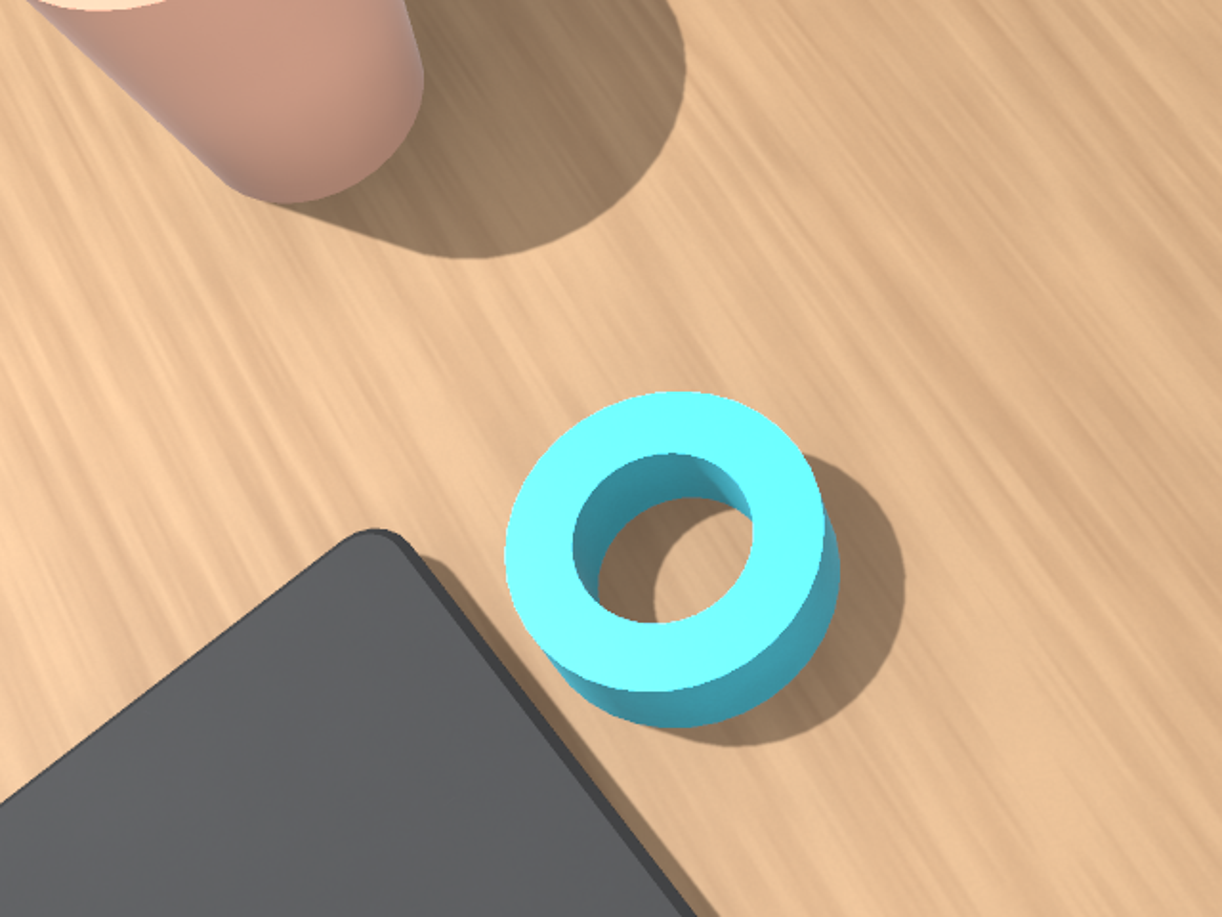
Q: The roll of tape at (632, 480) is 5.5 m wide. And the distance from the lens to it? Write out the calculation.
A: 5.5 m can't be right, so I'll go by the picture.
Physical size ≈ 5.5 cm
Edge pixels: (528, 633), (815, 489)
Apparent size = √((815 − 528)² + (633 − 489)²) = 321 px
Focal length ≈ 2250 px
Distance from the camera = focal length × physical size / apparent size = 2250 × 5.5 / 321 = 38.6 cm
